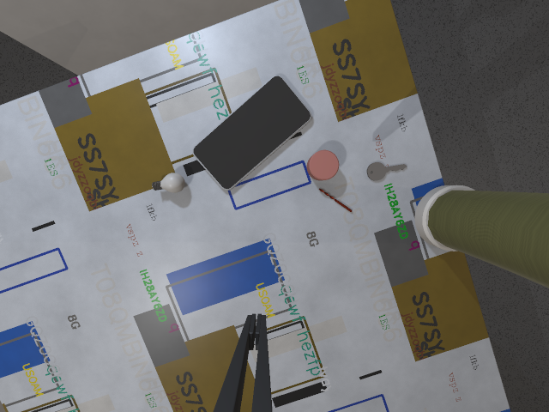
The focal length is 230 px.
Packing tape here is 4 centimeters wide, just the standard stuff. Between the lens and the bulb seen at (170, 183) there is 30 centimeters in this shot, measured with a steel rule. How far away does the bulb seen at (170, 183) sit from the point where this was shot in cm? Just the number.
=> 30
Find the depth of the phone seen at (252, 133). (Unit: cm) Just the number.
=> 31.3
